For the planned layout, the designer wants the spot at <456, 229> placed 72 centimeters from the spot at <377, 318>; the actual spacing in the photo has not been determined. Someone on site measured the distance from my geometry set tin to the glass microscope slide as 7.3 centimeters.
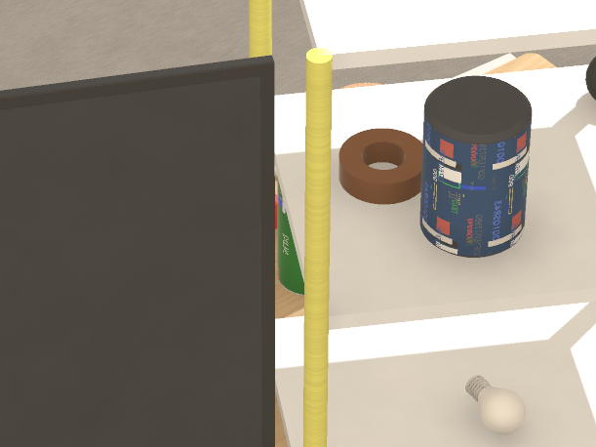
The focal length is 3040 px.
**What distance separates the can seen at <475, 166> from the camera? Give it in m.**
2.07 metres.

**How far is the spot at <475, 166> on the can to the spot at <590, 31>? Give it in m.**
0.16 metres.

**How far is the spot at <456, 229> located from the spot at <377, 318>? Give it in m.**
0.09 metres.

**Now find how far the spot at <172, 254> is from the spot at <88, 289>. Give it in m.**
0.06 metres.

